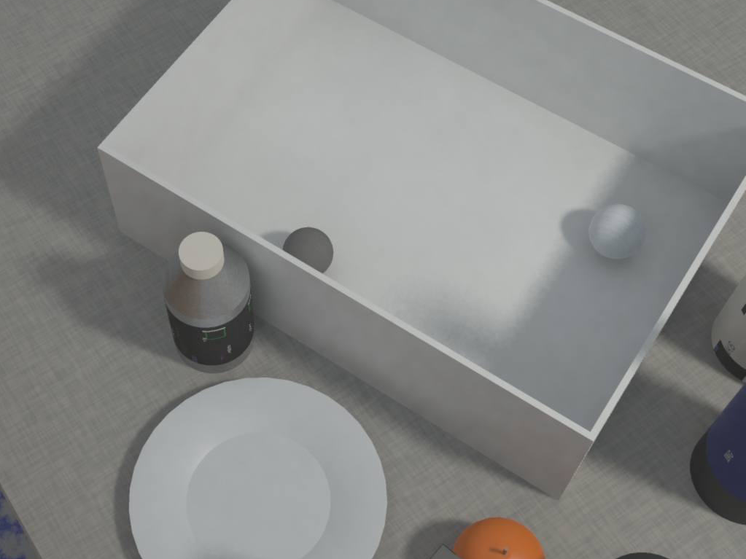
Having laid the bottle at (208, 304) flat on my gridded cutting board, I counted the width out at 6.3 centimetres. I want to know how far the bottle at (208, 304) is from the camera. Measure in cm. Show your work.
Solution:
True size = 6.3 cm (from the question)
Edge pixels: (167, 310), (250, 294)
Size in the image = sqrt((250 - 167)**2 + (310 - 294)**2) = 85 px
Focal length ~ 1200 px
Depth = focal length * true size / size in the image = 1200 * 6.3 / 85 = 88.9 cm
